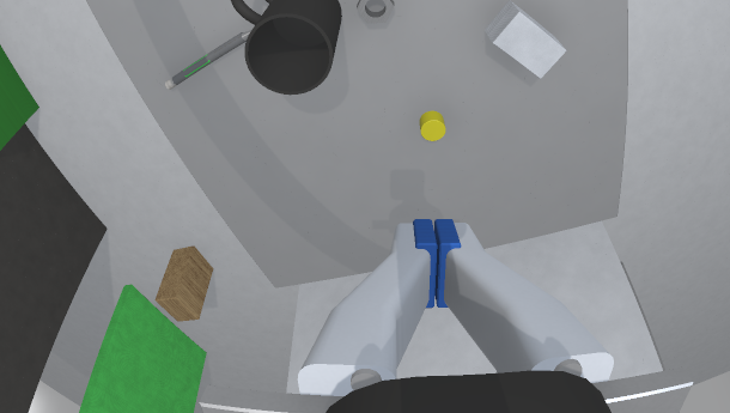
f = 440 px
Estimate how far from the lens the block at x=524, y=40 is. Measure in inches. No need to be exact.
15 in.
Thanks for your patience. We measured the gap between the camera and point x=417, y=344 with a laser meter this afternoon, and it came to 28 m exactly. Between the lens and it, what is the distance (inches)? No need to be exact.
I think there's been a mix-up: it looks like 28 in, not 28 m.
